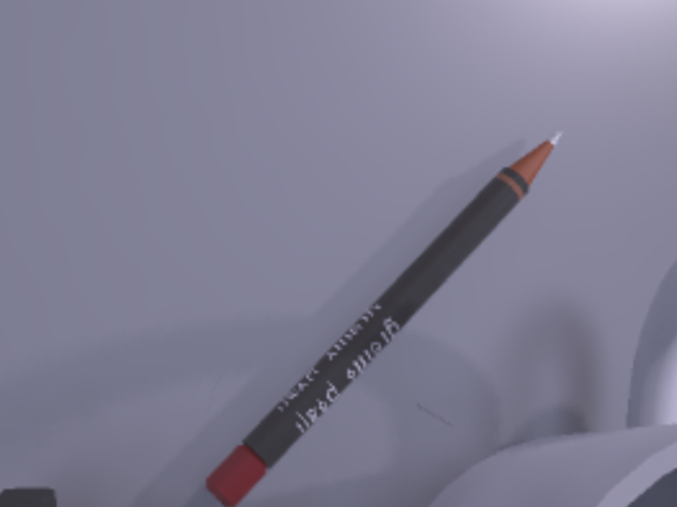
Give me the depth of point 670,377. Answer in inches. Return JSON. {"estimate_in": 8.6}
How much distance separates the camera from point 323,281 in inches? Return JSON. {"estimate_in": 9.2}
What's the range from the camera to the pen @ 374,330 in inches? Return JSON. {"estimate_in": 8.9}
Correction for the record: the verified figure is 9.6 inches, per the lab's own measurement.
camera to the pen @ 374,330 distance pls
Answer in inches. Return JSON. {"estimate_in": 9.6}
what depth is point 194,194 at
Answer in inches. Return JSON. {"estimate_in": 9.9}
